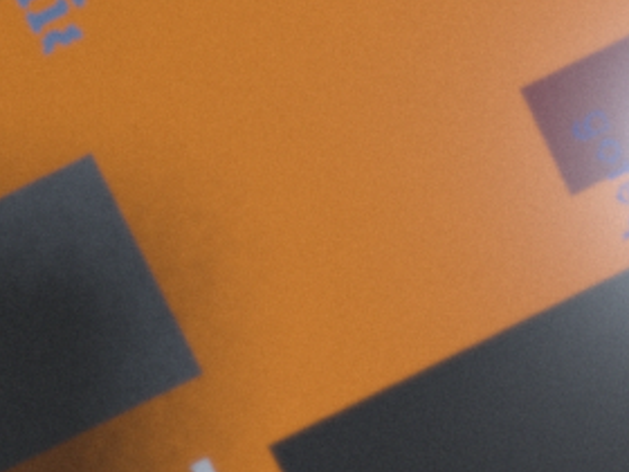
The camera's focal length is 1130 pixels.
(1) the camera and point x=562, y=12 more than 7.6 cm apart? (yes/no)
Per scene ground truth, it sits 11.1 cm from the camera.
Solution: yes
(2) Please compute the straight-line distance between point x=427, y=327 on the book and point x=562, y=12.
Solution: As the crow flies, point x=427, y=327 on the book to point x=562, y=12 is 3.4 cm.
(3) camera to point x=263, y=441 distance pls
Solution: The distance between the lens and point x=263, y=441 is 11.2 cm.
